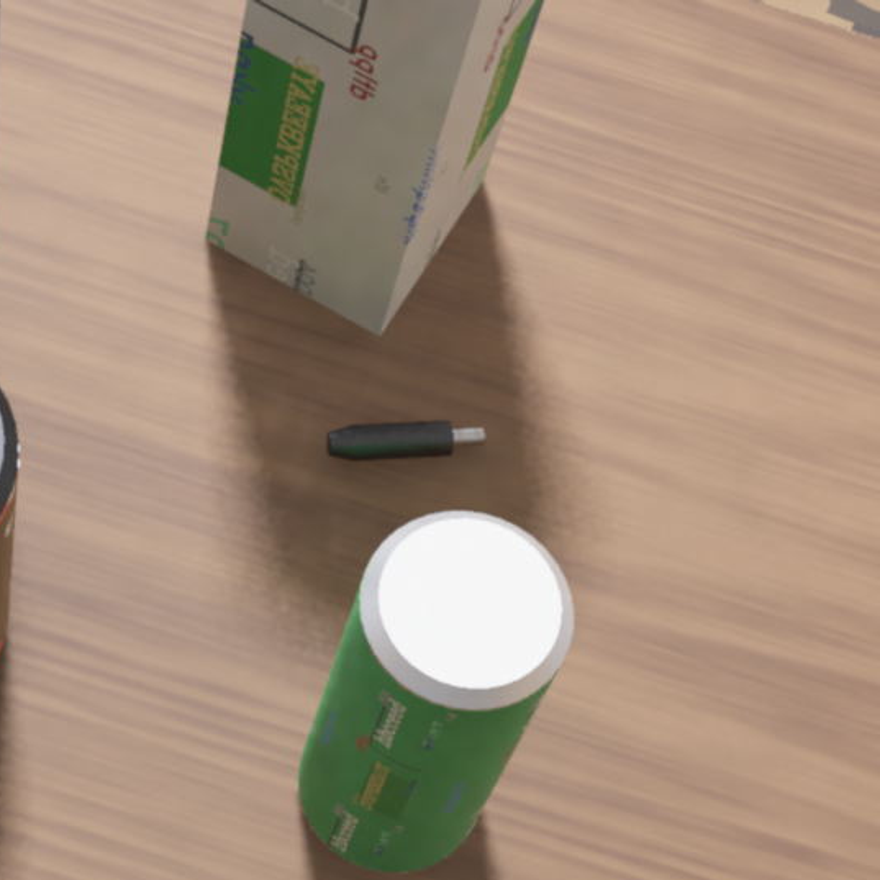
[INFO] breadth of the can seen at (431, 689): 51mm
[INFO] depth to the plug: 820mm
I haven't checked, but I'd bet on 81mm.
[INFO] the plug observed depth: 820mm
